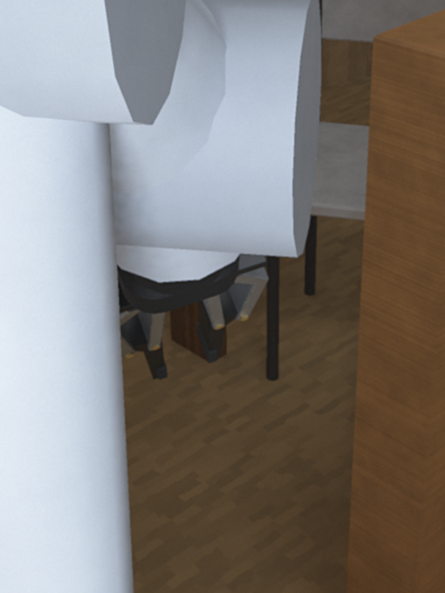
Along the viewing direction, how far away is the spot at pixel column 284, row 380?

265.2 cm

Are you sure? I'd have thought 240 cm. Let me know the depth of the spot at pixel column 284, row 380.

265.2 cm

